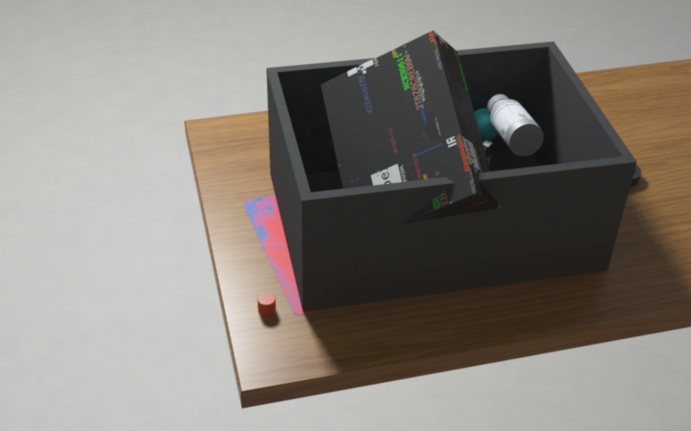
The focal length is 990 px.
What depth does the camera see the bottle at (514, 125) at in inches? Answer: 46.8
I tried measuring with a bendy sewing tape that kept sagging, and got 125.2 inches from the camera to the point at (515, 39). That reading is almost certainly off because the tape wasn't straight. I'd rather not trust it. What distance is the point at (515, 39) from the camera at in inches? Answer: 117.6
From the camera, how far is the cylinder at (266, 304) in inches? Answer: 44.7
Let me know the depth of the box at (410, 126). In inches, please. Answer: 44
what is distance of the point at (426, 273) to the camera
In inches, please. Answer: 45.5
